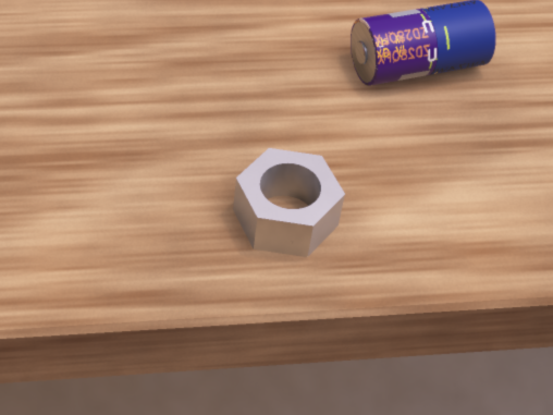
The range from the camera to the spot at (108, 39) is 17.7 inches.
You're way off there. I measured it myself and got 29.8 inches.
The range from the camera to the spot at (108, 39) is 29.8 inches.
